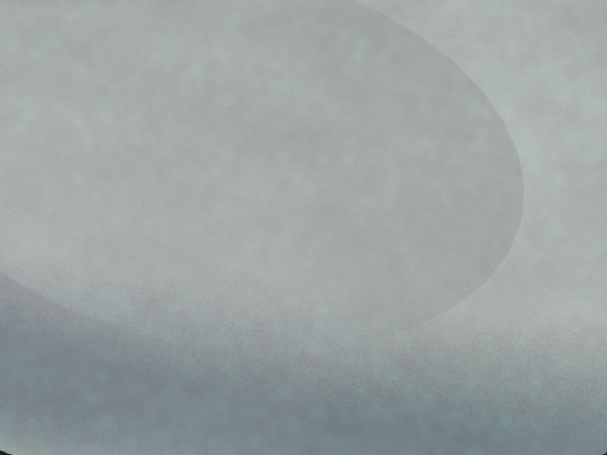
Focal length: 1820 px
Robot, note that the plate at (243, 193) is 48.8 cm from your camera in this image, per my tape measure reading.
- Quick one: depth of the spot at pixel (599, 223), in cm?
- 49.6 centimetres
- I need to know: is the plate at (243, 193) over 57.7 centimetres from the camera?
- No
